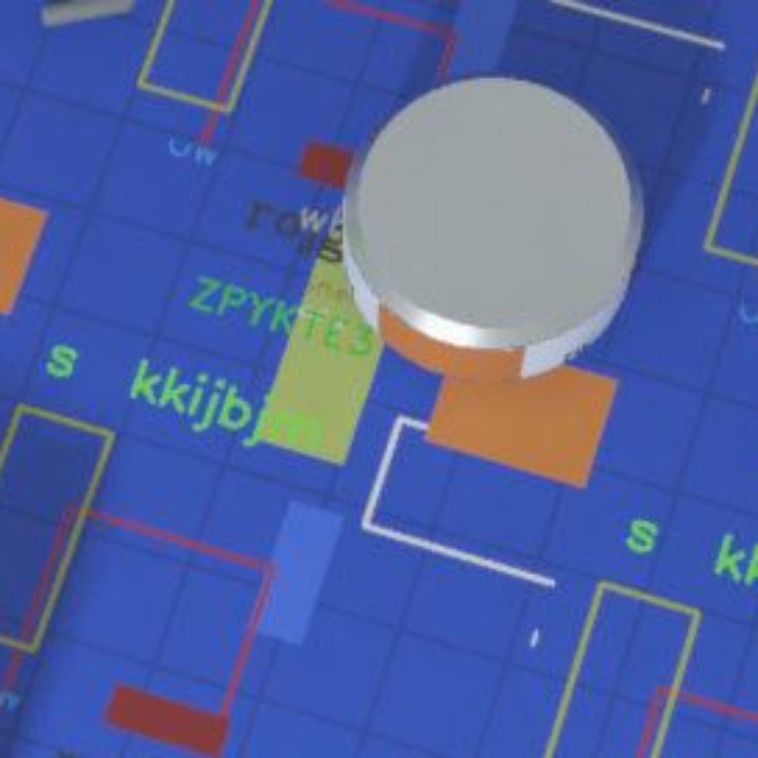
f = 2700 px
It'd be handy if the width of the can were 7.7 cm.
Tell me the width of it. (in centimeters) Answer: 8.3 cm
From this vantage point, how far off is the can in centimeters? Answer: 76.2 cm
